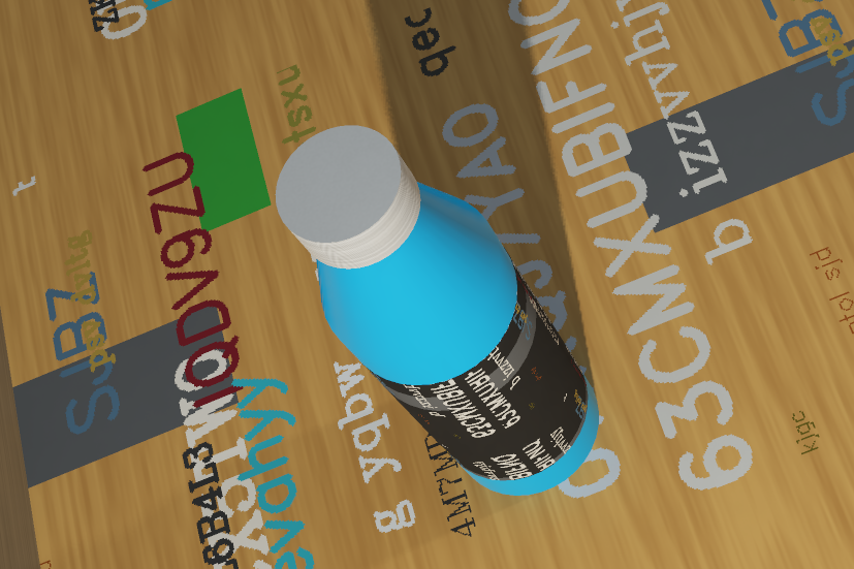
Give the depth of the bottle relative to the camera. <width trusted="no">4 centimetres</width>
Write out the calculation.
Physical size ≈ 4.6 cm
Endpoints: (370, 371), (503, 246)
Apparent size = √((503 − 370)² + (371 − 246)²) = 183 px
Focal length ≈ 1510 px
Depth = focal length × physical size / apparent size = 1510 × 4.6 / 183 = 38.0 cm
